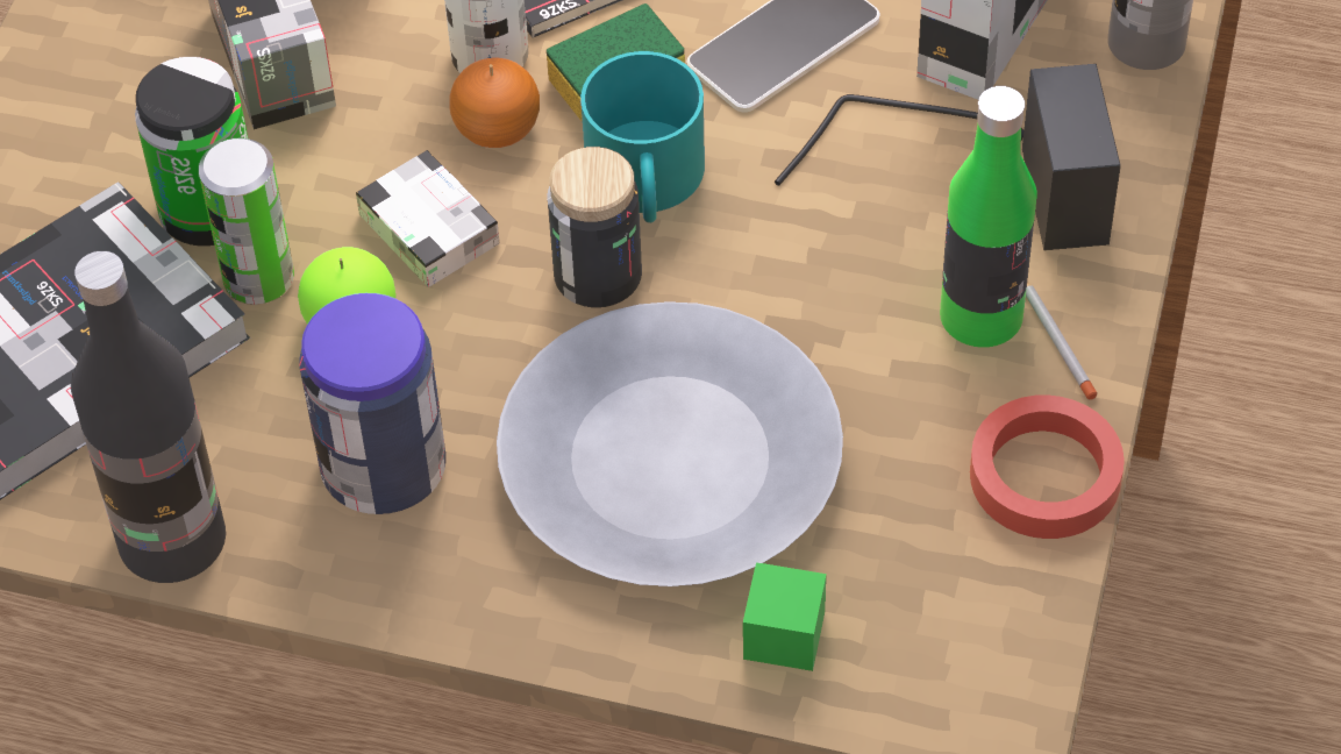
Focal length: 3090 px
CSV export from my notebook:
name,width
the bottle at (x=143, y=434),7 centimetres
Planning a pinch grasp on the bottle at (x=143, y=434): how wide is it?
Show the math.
Actual size = 7.0 cm (given)
So the width is 7.0 cm.
